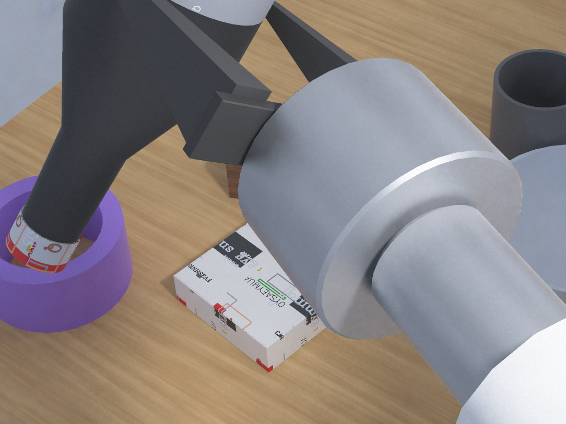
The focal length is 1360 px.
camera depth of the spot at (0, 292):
34.7 inches.
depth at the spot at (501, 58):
42.2 inches.
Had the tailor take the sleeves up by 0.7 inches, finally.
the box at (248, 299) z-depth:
34.4 inches.
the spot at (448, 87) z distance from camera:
41.4 inches.
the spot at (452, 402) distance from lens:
33 inches.
